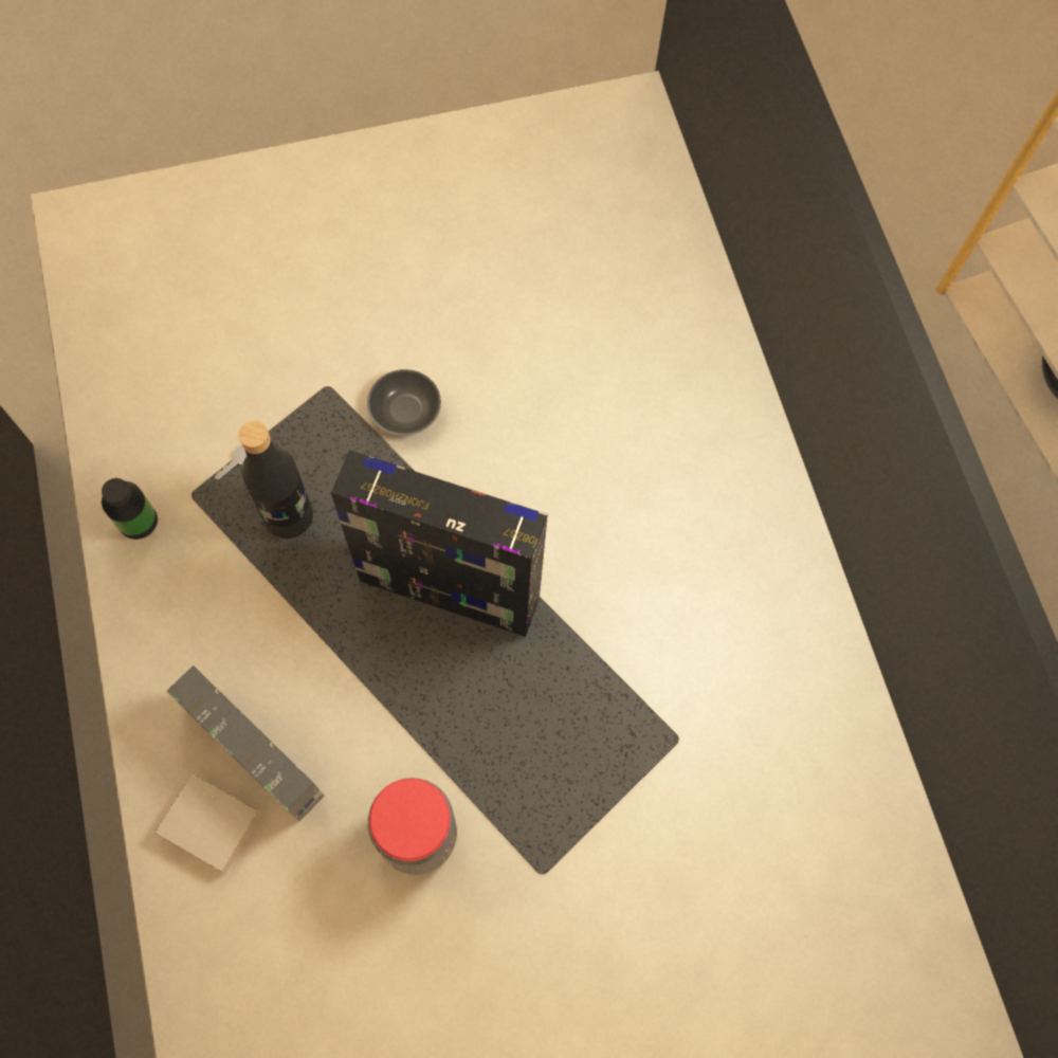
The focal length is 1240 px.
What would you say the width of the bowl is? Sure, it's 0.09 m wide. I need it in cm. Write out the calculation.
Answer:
True size ~ 9.0 cm (from the question)
So the width is 9.0 cm.
